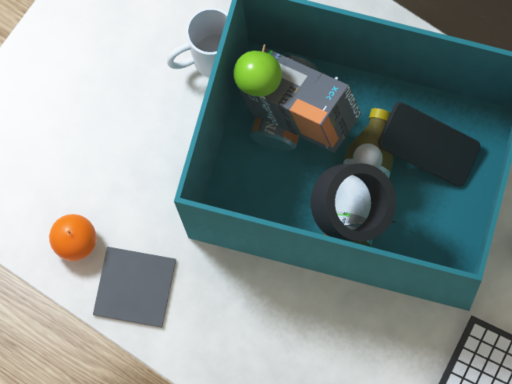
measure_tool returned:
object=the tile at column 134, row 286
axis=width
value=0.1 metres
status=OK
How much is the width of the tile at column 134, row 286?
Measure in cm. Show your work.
Actual size = 10.0 cm (from the question)
There's nothing to calculate: the width is 10.0 cm.
